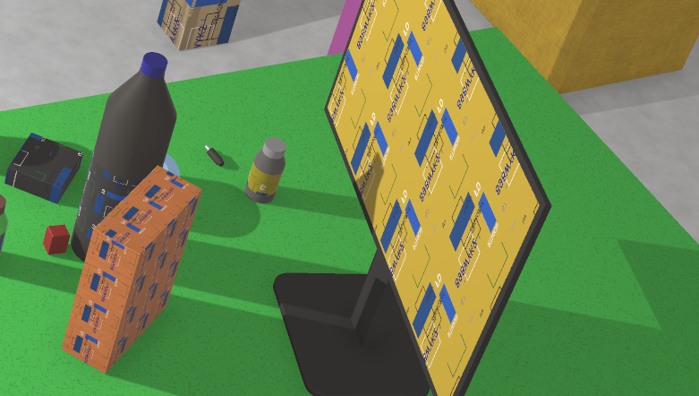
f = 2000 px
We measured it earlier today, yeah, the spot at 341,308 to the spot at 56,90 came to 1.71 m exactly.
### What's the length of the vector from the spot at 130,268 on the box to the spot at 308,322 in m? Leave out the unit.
0.34

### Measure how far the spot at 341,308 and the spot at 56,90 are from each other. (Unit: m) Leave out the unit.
1.71

